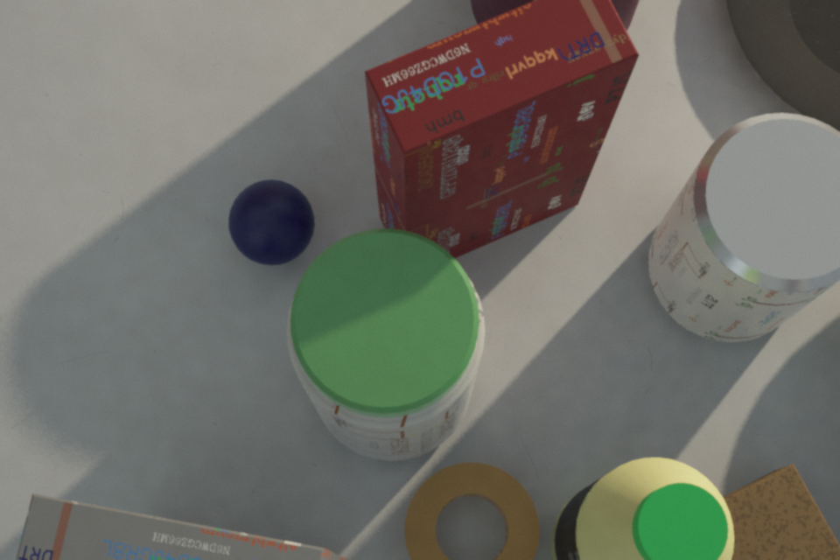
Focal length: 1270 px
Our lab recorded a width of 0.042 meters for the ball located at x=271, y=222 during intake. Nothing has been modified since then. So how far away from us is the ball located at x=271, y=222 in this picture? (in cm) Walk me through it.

Physical size ≈ 4.2 cm (given)
Endpoints: (228, 222), (314, 222)
Apparent size = 314 − 228 = 86 px
Depth = focal length × physical size ÷ apparent size = 1270 × 4.2 ÷ 86 = 62.0 cm
